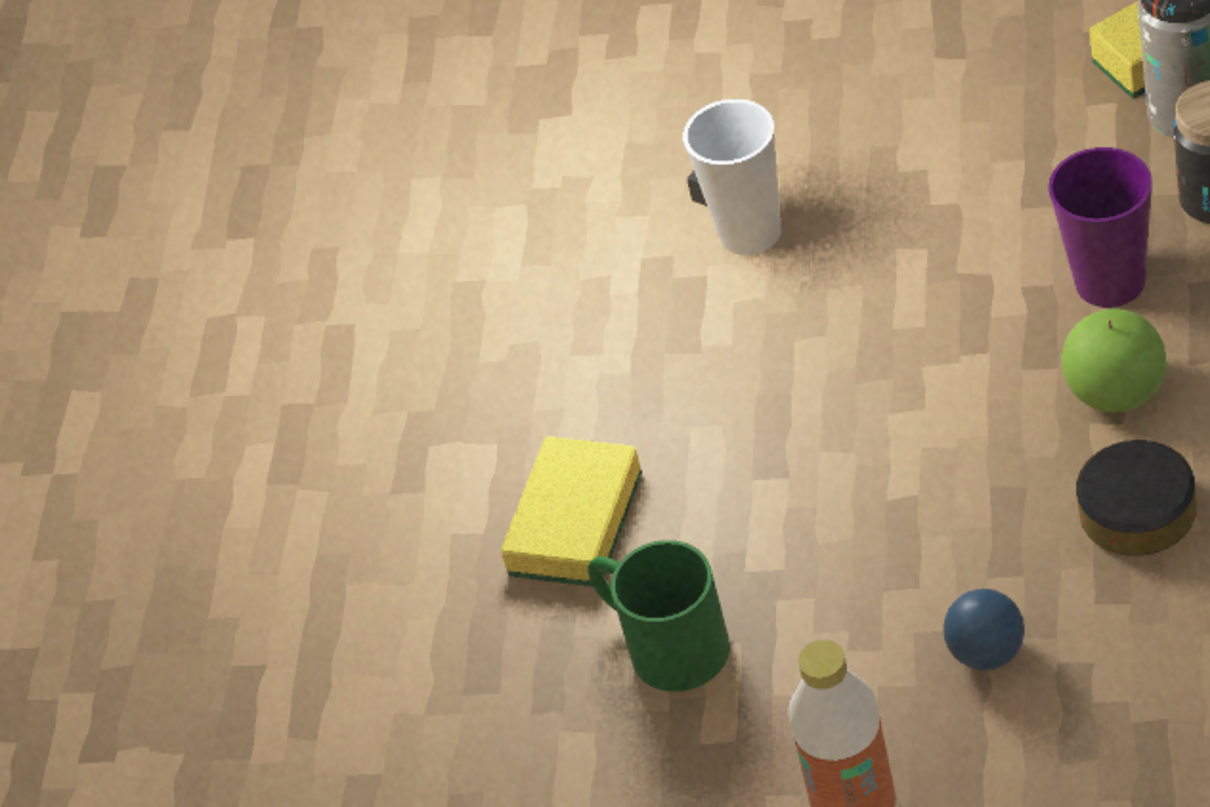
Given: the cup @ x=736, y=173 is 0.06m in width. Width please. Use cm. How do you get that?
True size = 6.0 cm (your figure)
There's nothing to calculate: the width is 6.0 cm.
